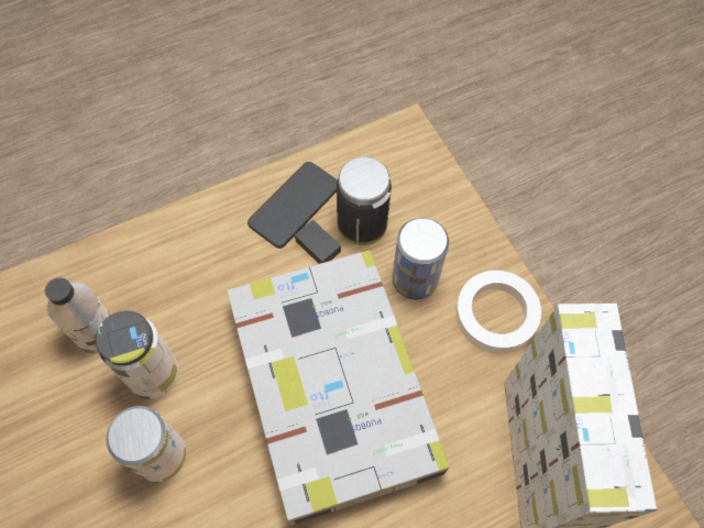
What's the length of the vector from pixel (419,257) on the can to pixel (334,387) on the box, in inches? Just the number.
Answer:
7.6
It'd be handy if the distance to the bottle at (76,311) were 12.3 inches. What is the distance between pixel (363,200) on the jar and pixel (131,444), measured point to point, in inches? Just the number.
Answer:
15.9
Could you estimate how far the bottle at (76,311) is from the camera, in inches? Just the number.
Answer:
34.2
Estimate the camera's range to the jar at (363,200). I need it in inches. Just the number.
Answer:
36.6
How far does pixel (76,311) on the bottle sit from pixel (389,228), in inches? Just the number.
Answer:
17.4
